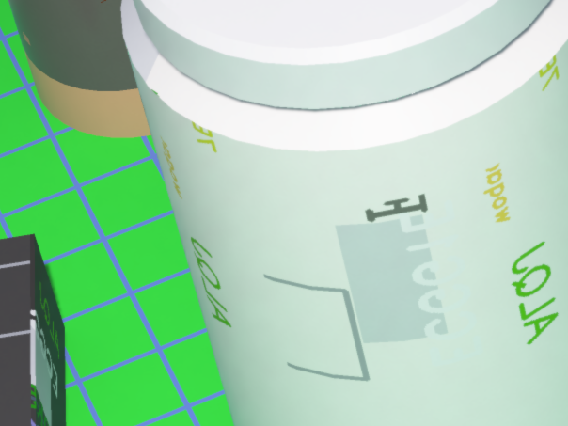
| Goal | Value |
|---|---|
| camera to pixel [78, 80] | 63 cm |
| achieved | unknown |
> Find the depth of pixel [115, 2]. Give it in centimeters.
84.3 cm.
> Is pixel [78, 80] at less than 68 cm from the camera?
No.
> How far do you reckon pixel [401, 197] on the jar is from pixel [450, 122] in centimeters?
1.8 cm.
